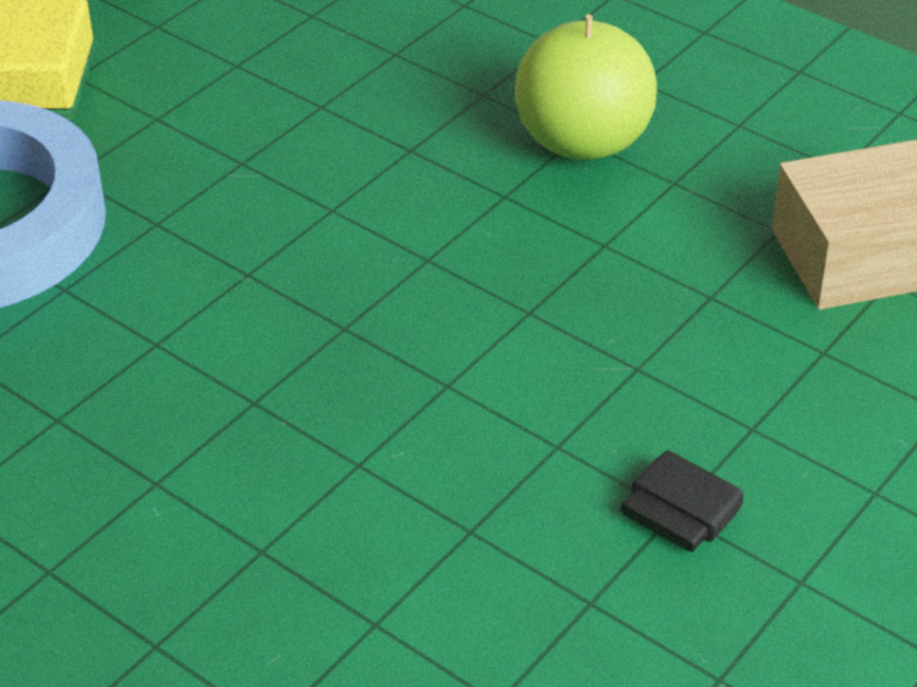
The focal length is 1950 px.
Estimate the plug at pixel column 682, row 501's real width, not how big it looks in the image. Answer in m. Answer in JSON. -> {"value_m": 0.036}
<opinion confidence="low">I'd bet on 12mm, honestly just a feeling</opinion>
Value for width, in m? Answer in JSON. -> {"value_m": 0.036}
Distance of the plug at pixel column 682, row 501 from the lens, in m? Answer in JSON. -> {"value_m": 0.686}
